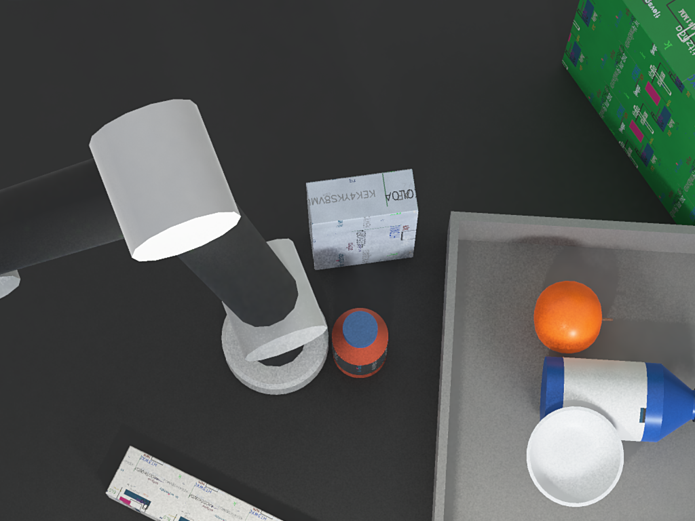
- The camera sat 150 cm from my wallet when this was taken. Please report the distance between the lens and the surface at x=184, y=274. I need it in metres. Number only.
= 2.09
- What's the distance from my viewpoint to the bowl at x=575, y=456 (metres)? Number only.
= 2
